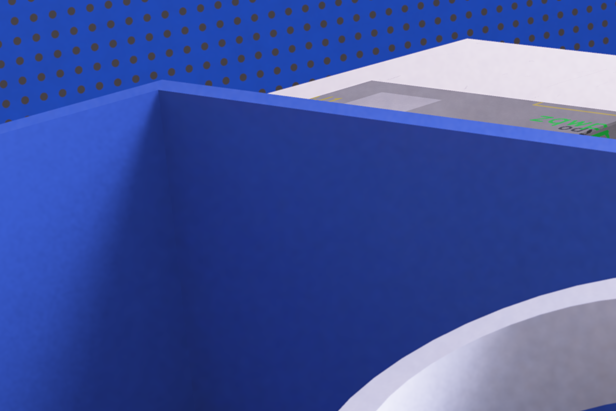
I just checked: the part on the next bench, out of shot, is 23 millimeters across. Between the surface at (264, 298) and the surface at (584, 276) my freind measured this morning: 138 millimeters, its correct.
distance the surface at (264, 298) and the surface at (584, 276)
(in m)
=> 0.138 meters
